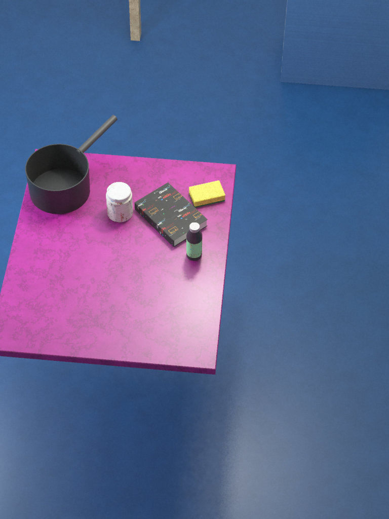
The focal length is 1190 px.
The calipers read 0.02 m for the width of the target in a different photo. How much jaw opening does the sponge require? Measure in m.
0.07
